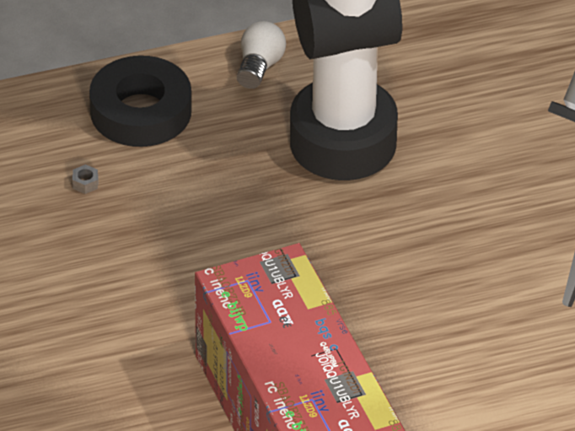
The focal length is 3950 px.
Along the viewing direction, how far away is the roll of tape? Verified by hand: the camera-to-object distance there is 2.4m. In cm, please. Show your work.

Depth = 240.0 cm (your figure)
No estimate is needed, so the answer is 240.0 cm.
